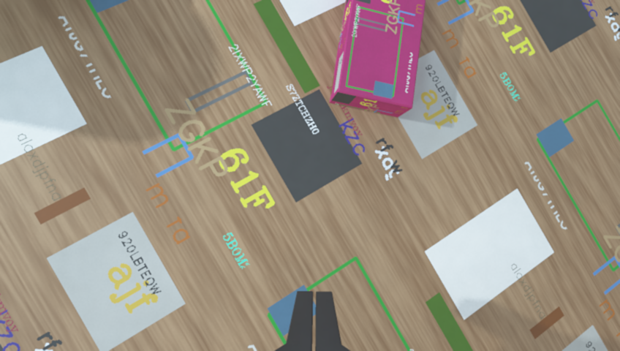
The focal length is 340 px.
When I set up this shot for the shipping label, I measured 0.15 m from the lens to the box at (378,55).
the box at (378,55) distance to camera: 0.15 m
